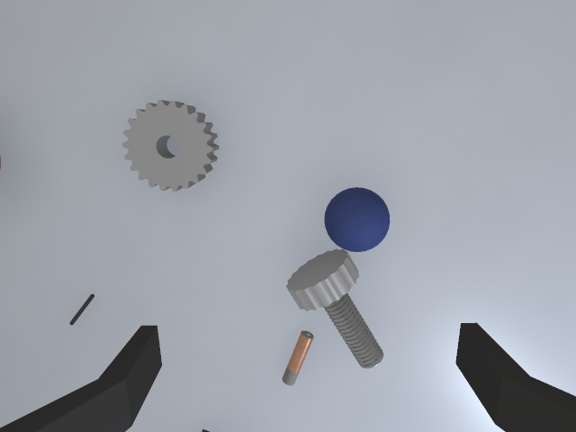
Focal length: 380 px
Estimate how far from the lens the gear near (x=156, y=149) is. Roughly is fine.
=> 0.24 m
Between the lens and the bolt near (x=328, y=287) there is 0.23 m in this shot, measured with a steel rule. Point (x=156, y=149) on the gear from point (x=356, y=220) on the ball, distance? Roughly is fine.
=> 0.13 m
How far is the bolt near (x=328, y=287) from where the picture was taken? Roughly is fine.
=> 0.23 m
